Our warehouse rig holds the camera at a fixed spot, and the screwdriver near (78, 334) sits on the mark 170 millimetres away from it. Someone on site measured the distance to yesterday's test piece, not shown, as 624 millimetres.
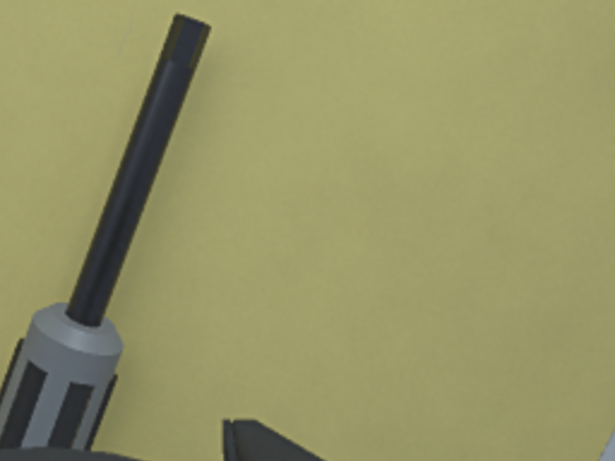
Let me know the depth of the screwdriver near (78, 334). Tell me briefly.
170 millimetres from the camera.
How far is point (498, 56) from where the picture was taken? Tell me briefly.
That's 196 millimetres.
